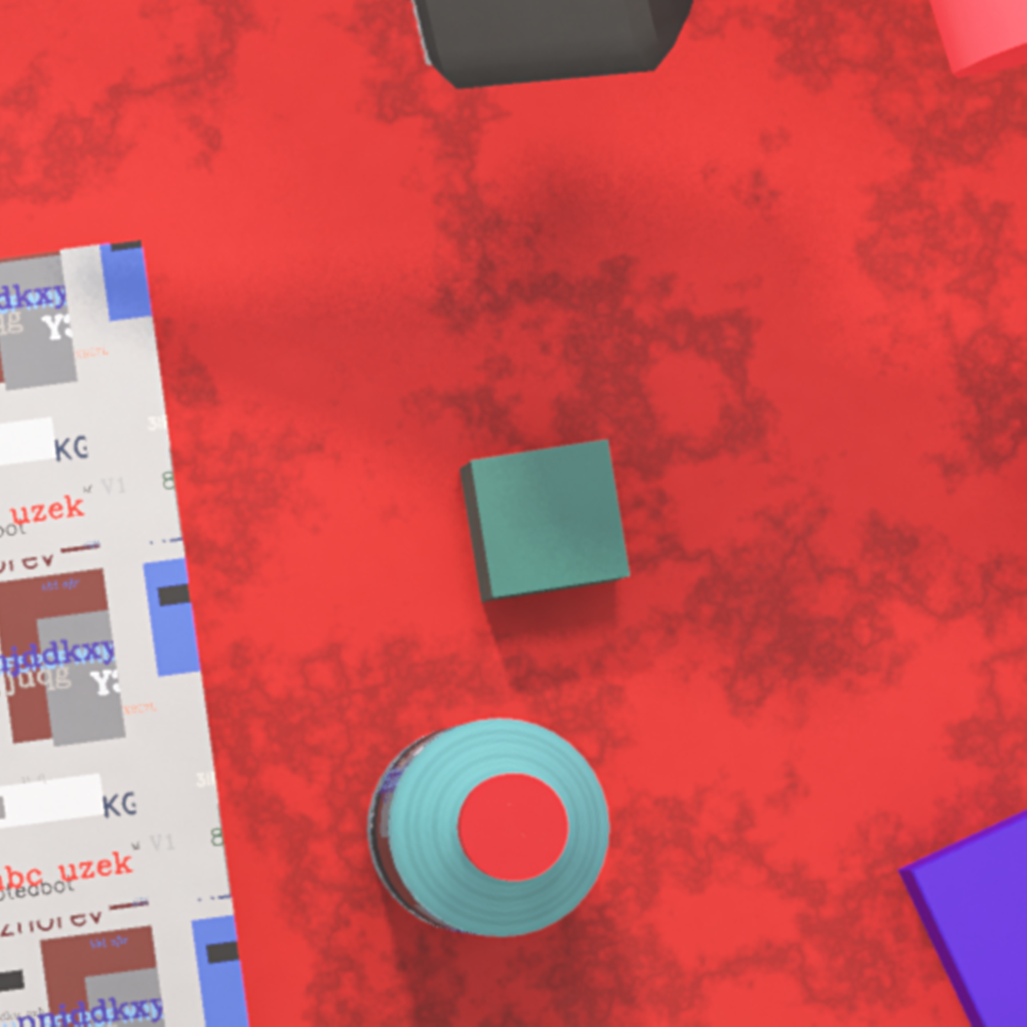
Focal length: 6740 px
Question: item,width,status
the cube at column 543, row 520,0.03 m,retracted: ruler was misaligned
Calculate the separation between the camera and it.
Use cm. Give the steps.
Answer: Physical span ≈ 4.4 cm
Endpoints: (471, 532), (618, 509)
Span in pixels = sqrt((618 - 471)^2 + (532 - 509)^2) = 149 px
Distance = focal length * physical span / span in pixels = 6740 * 4.4 / 149 = 199.0 cm
